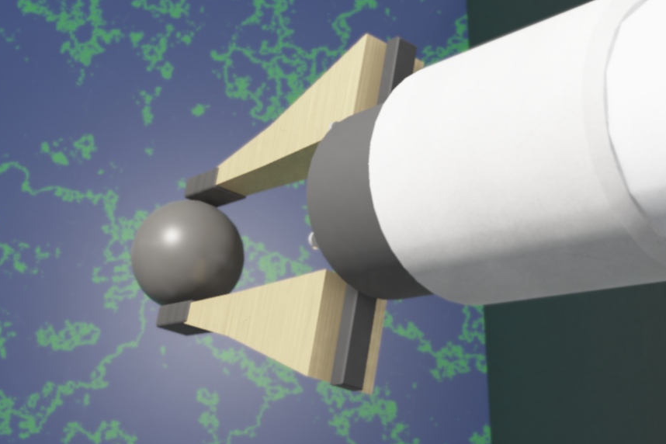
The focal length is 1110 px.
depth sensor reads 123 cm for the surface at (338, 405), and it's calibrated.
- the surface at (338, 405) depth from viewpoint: 123 cm.
